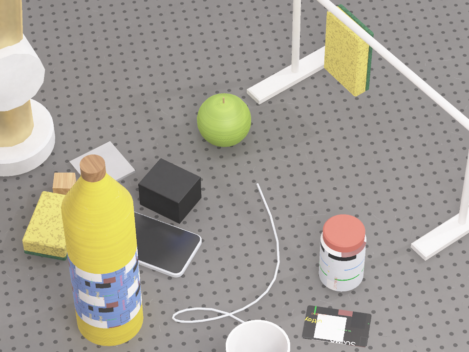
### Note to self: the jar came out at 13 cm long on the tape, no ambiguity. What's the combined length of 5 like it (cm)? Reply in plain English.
That comes to 65 cm.

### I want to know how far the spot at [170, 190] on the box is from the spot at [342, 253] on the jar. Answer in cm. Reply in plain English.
33 cm

